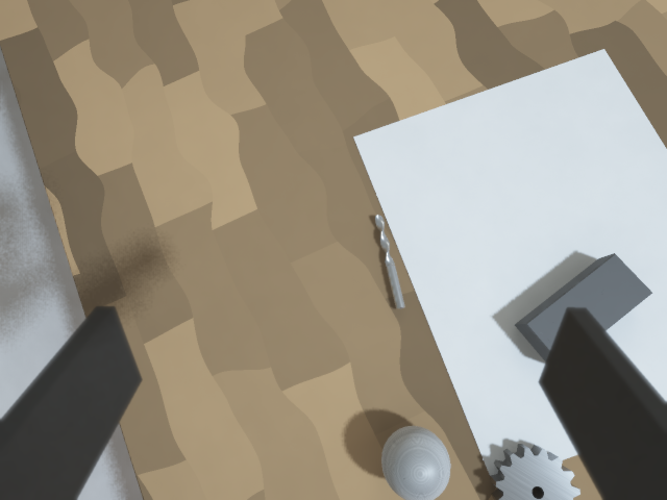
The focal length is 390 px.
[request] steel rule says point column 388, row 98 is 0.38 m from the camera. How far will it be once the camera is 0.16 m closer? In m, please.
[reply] That comes to 0.22 m.
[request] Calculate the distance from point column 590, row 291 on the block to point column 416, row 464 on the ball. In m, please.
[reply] Straight line: 0.188 m.
